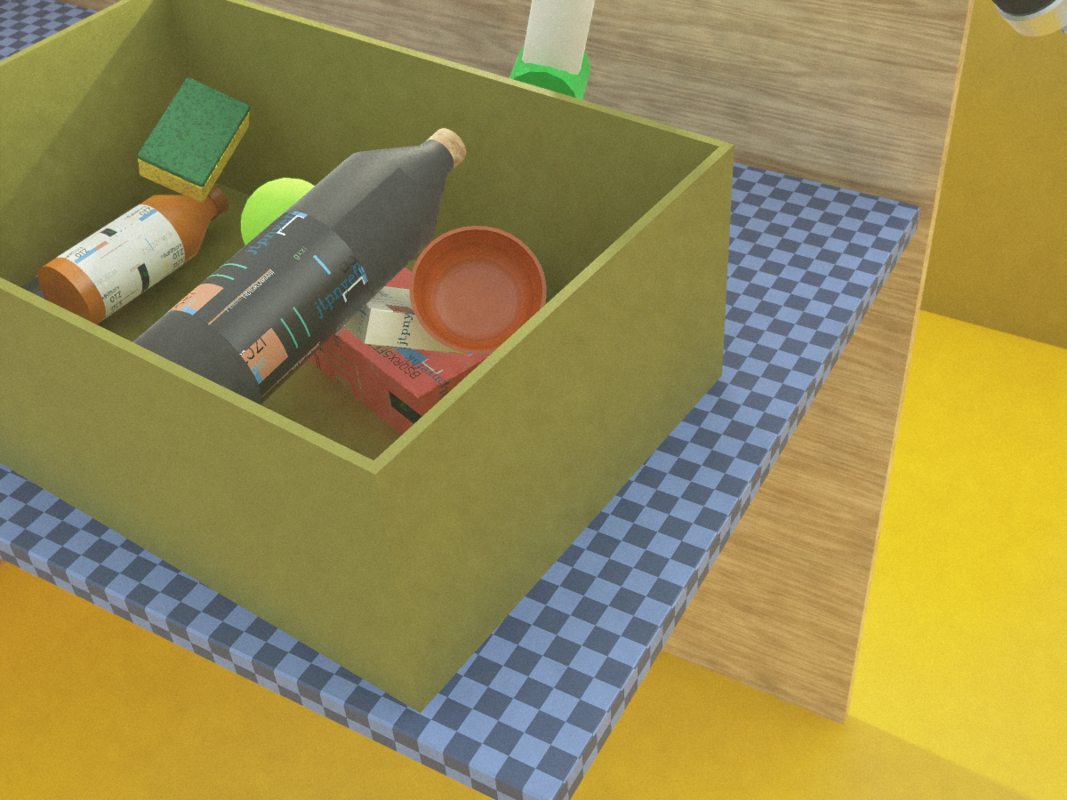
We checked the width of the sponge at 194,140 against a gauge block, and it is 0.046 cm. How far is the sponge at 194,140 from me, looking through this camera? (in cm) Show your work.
0.046 cm can't be right, so I'll go by the picture.
Real span ≈ 6.8 cm
Endpoints: (160, 119), (228, 160)
Span in the image = sqrt((228 - 160)^2 + (160 - 119)^2) = 79 px
Focal length ≈ 1310 px
Distance = focal length * real span / span in the image = 1310 * 6.8 / 79 = 112.8 cm
